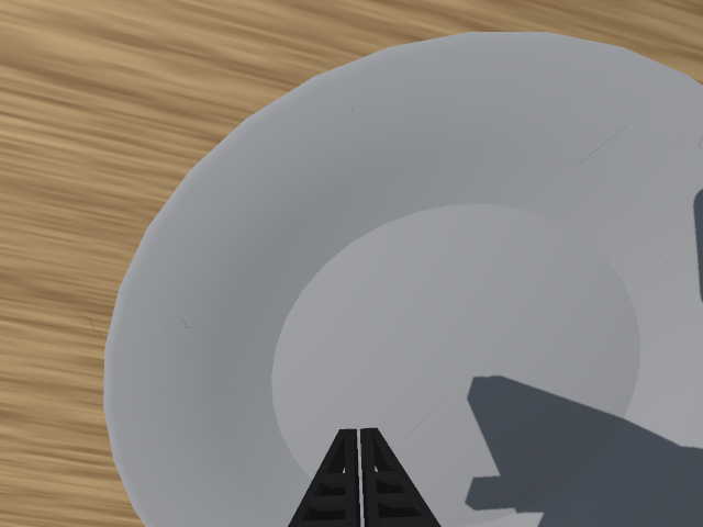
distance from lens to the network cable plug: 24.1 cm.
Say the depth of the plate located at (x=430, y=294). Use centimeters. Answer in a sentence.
It's 18.3 cm away.
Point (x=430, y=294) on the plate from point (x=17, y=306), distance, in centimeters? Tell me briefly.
Close to 13.9 cm.
